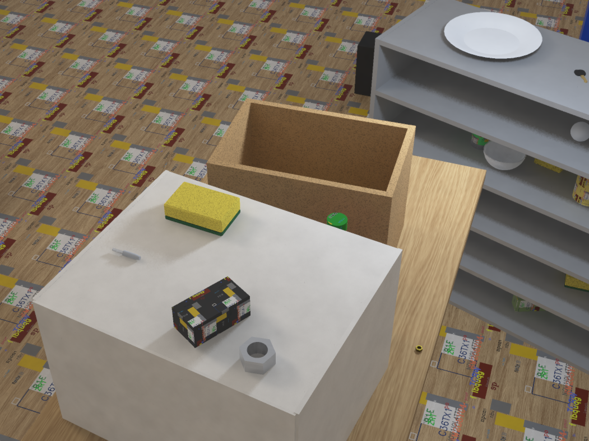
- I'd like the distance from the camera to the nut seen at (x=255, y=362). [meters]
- I'd estimate 1.017 meters.
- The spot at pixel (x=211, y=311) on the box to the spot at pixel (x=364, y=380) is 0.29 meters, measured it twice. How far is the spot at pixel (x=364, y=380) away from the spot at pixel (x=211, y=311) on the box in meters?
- According to the information above, 0.29 meters.
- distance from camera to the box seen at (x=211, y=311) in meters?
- The depth is 1.042 meters.
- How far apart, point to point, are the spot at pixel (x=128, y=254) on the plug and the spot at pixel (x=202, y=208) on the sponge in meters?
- 0.122 meters
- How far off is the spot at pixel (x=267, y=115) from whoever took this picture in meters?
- That's 1.512 meters.
